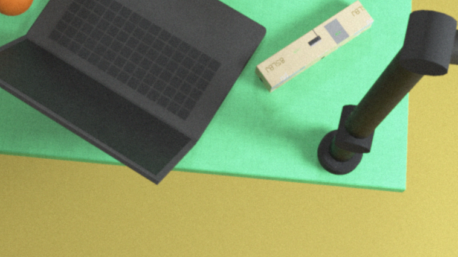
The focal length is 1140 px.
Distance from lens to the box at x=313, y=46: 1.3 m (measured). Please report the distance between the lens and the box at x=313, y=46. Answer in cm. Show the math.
Distance from the camera = 130.0 cm (given)
So the depth is 130.0 cm.
